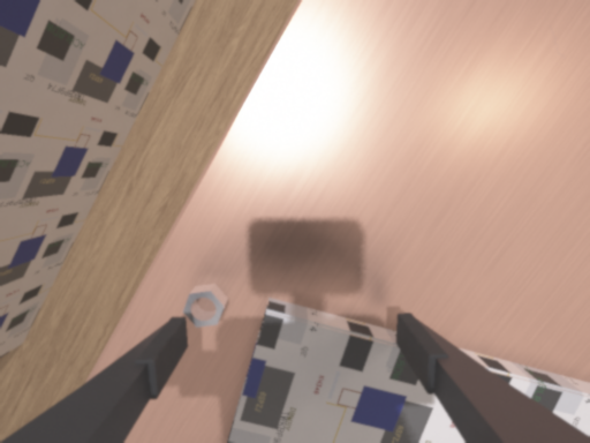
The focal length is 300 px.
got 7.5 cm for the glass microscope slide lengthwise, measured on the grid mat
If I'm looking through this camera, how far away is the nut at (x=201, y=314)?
Approximately 13.5 cm

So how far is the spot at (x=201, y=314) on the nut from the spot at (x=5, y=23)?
Approximately 46.8 cm

